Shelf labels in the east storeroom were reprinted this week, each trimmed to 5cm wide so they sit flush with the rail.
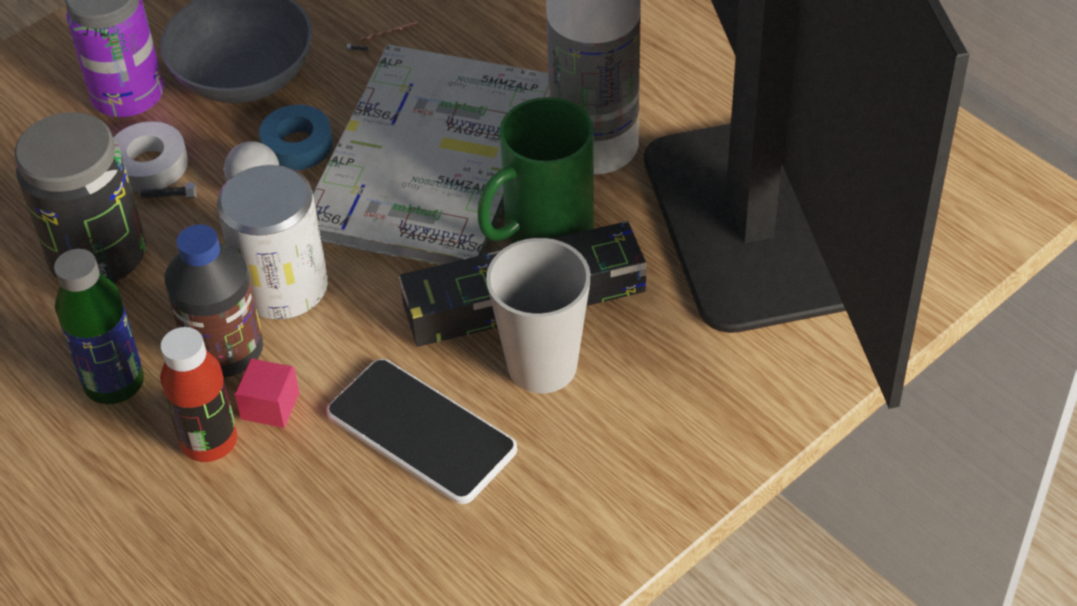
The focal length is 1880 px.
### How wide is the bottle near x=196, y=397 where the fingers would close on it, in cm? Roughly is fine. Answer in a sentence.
I'd estimate 4cm.

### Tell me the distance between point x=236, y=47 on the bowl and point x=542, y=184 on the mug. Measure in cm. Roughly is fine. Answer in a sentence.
The distance is about 39cm.

